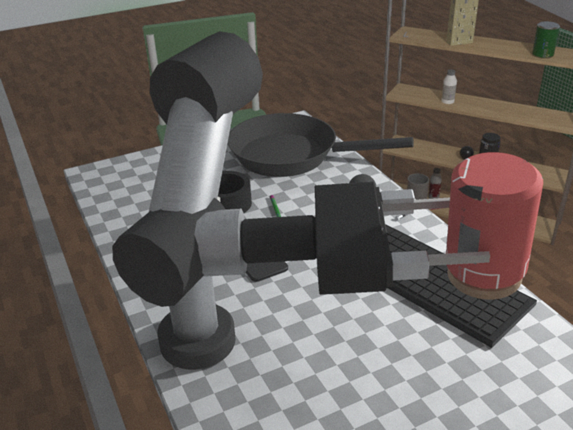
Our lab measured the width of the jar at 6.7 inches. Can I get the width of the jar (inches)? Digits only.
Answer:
6.7
